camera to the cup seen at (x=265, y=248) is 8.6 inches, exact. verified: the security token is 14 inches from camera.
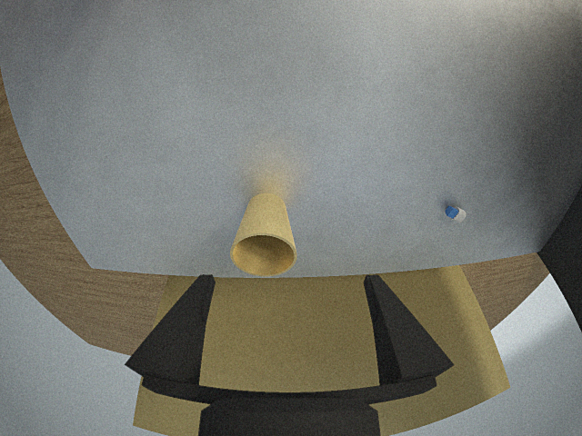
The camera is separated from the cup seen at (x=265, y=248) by 8.6 inches.
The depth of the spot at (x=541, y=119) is 6.1 inches.
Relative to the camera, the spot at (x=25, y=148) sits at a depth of 6.2 inches.
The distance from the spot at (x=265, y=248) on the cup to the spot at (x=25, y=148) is 12.1 inches.
